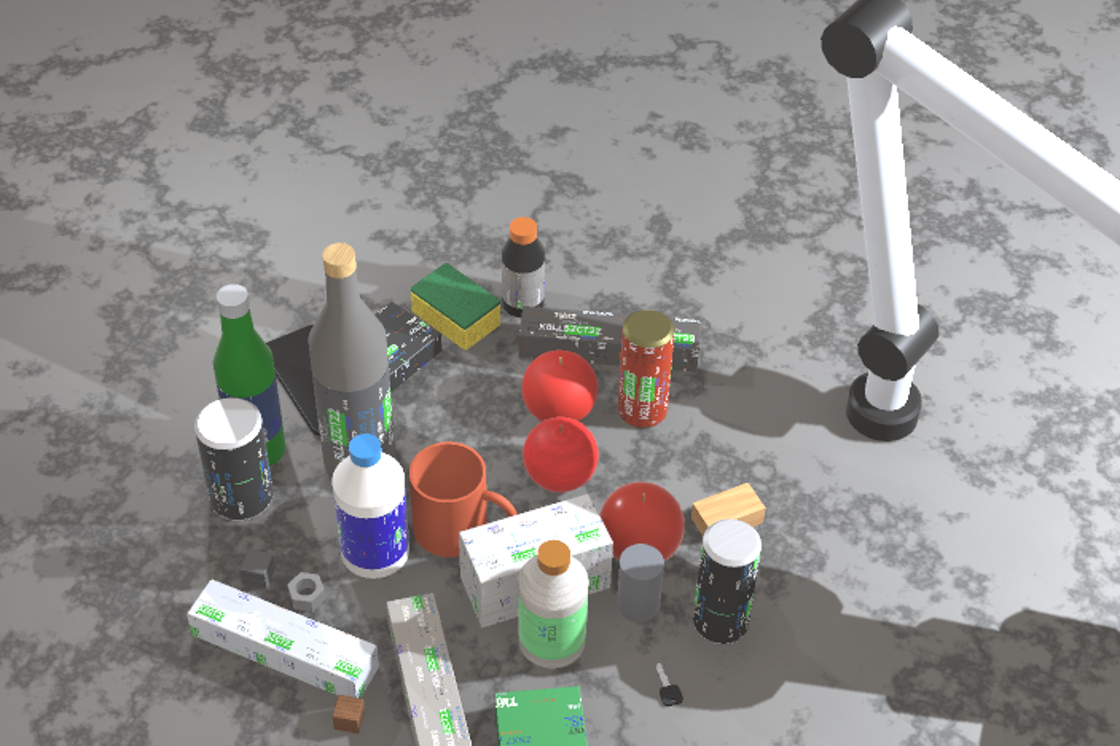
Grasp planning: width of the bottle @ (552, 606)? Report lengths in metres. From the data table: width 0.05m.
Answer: 0.05
